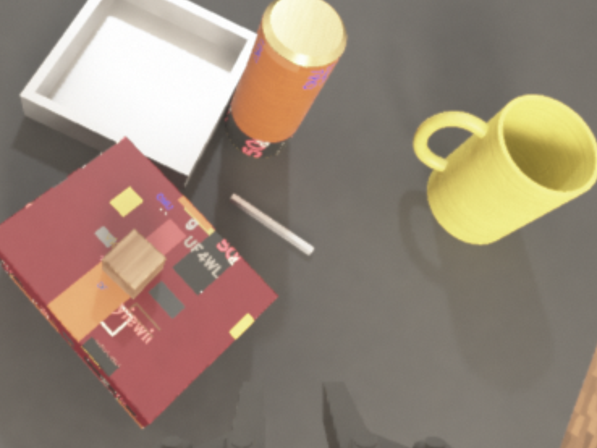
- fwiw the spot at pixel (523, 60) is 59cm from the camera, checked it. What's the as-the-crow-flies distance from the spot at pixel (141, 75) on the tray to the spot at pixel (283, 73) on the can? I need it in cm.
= 15.2
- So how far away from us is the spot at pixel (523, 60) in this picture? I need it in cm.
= 59
